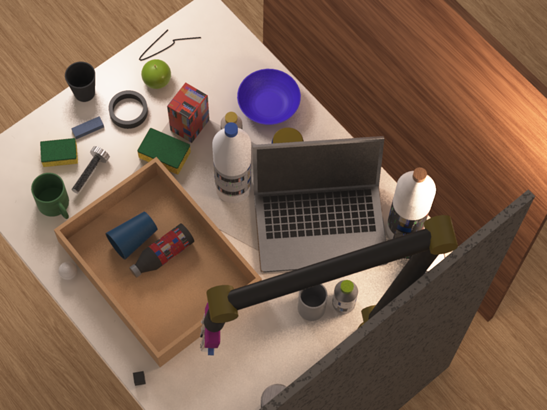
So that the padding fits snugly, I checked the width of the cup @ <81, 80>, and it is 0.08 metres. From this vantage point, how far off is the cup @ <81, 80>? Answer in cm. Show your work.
True span ≈ 8.0 cm, as given
Opposite edges: (66, 81), (95, 81)
Apparent span = 95 - 66 = 29 px
Focal length ≈ 1250 px
Depth = focal length * true span / apparent span = 1250 * 8.0 / 29 = 344.8 cm
